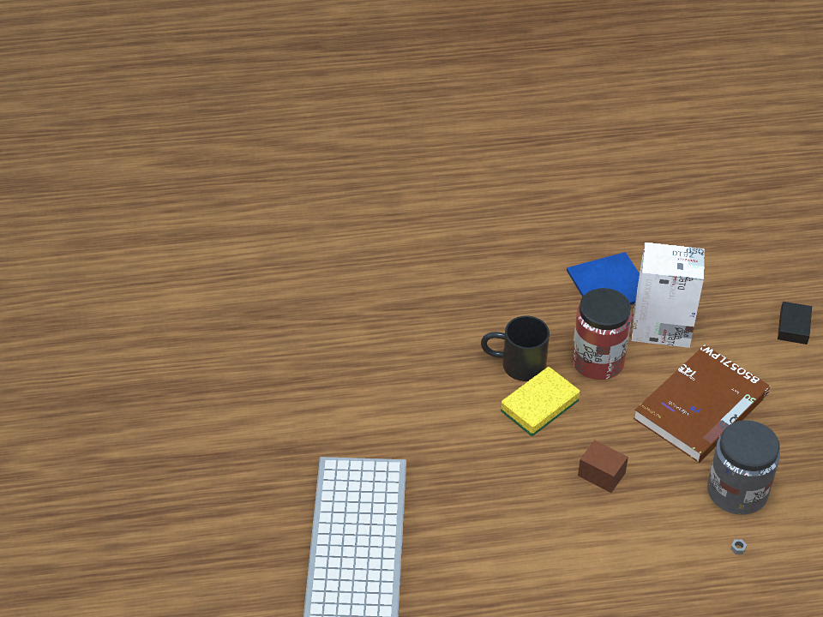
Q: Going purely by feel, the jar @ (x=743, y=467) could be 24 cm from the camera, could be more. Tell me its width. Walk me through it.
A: Depth ~ 213.5 cm
Edges: (713, 459), (774, 475)
Apparent span = sqrt((774 - 713)**2 + (475 - 459)**2) = 63 px
Focal length ~ 1500 px
Physical span = depth * apparent span / focal length = 213.5 * 63 / 1500 = 9.0 cm
